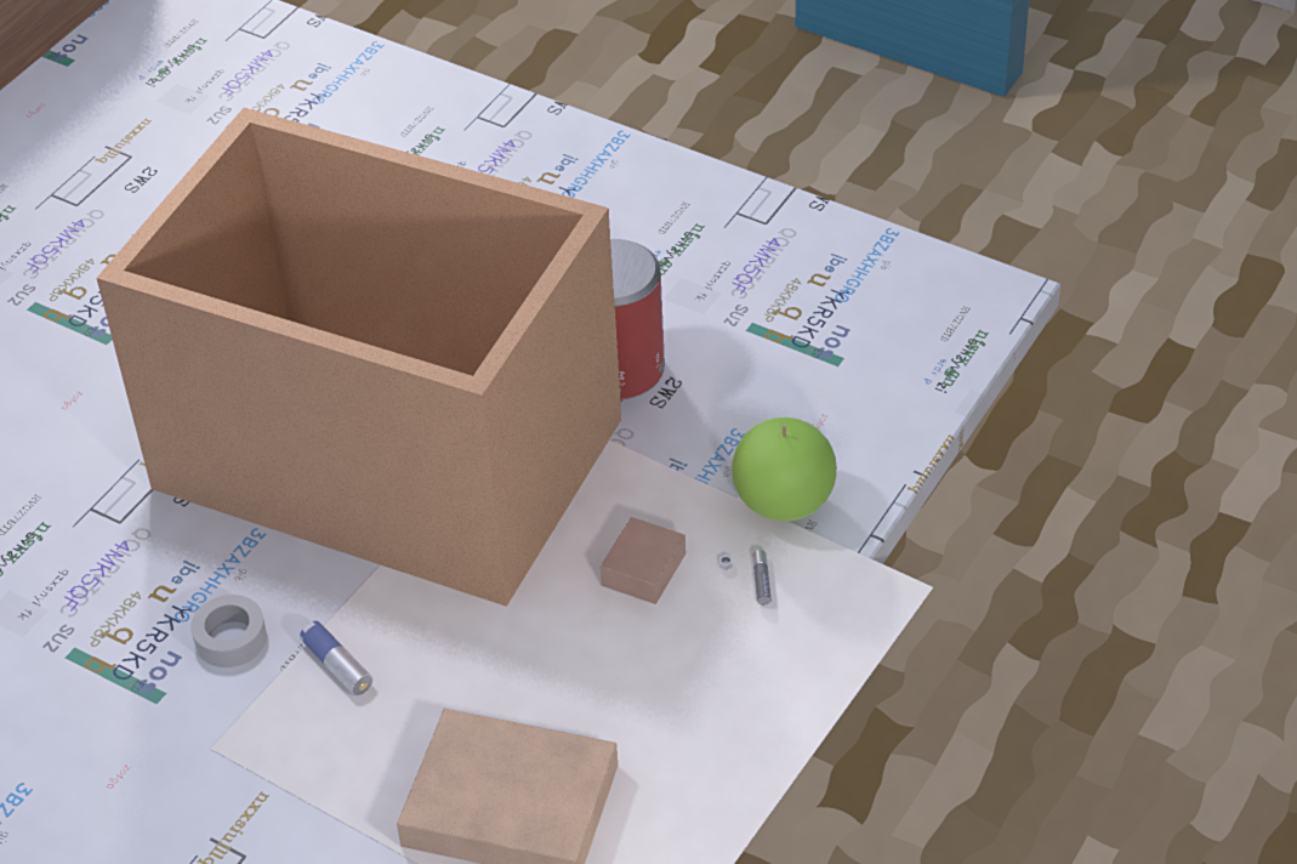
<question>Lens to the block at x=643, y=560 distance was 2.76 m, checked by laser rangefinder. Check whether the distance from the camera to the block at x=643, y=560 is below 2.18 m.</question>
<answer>No</answer>
